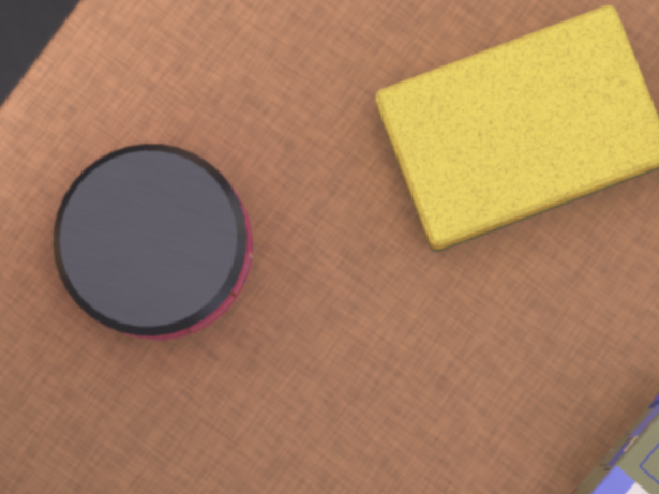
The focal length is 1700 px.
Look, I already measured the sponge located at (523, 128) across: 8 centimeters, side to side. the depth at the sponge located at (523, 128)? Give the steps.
Physical size ≈ 8.0 cm (given)
Opposite edges: (493, 47), (553, 207)
Size in pixels = √((553 - 493)² + (207 - 47)²) = 171 px
Depth = focal length · physical size / size in pixels = 1700 · 8.0 / 171 = 79.5 cm
